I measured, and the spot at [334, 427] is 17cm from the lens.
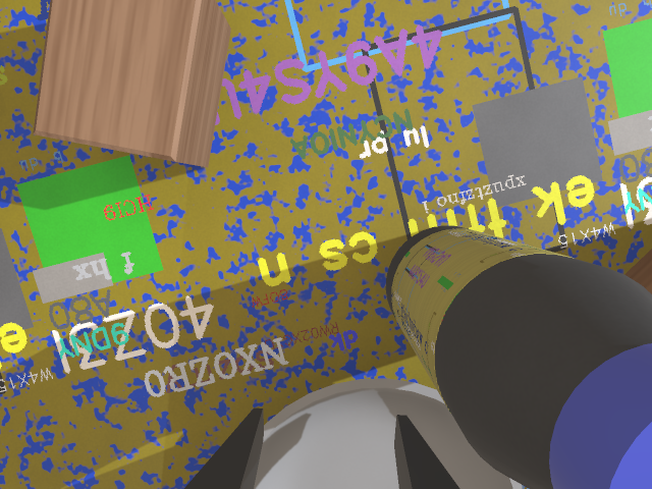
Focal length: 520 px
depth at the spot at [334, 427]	17cm
